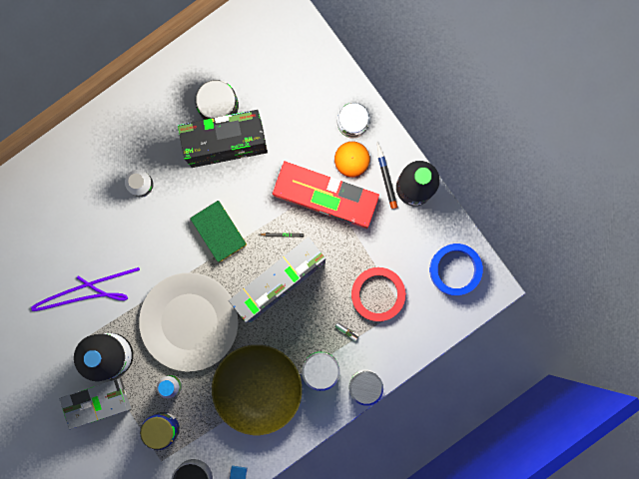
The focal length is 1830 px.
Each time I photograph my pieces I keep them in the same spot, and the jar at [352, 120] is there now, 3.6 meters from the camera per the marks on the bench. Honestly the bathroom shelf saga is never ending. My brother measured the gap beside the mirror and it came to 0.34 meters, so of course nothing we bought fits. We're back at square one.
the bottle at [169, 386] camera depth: 3.5 meters
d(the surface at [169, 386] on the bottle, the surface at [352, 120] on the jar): 0.6 meters
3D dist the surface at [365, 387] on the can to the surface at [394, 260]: 0.3 meters
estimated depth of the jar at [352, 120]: 3.6 meters
